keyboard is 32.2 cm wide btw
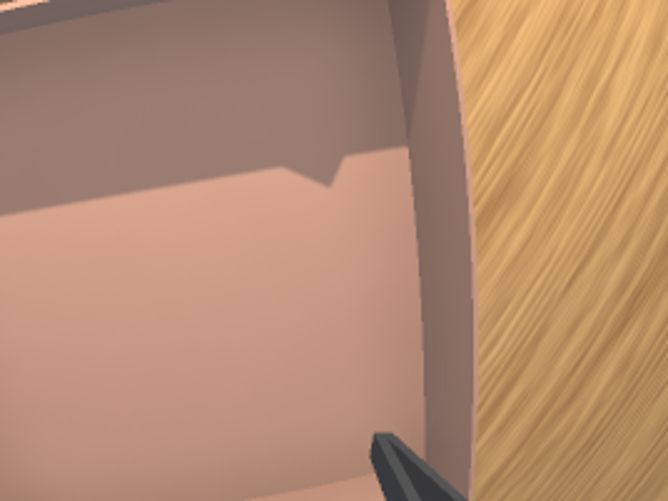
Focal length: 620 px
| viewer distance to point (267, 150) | 25.2 cm |
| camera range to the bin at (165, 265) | 25.4 cm |
